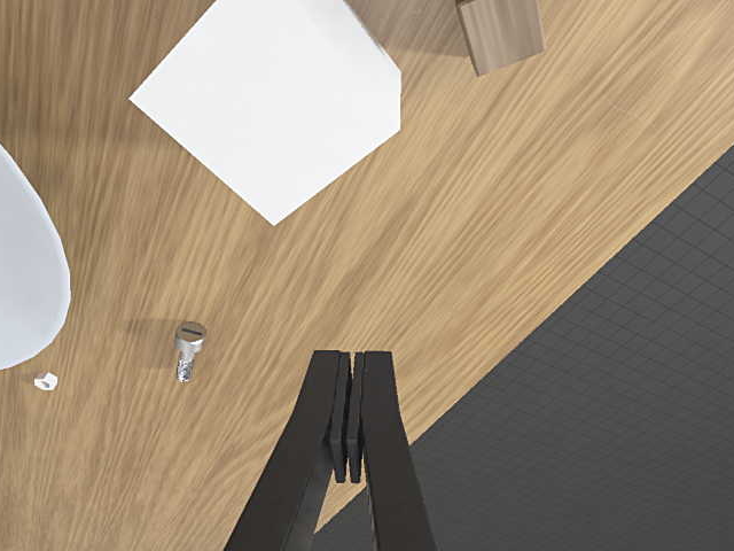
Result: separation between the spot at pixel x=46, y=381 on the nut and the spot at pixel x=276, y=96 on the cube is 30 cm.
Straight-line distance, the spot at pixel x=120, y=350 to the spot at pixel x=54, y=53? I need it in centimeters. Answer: 18.9 cm.
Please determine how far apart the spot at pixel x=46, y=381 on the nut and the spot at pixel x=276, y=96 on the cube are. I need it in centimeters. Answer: 30 cm.
